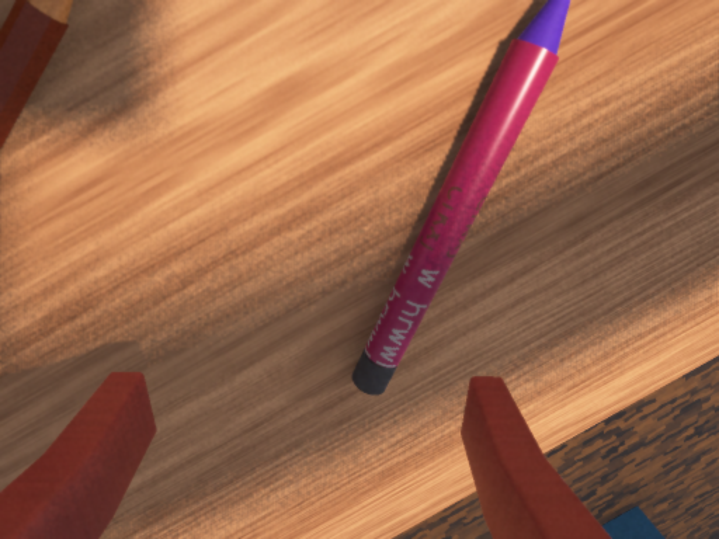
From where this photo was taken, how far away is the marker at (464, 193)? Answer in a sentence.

I'd estimate 132 mm.

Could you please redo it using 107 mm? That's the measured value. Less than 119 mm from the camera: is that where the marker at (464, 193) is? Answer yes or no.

yes

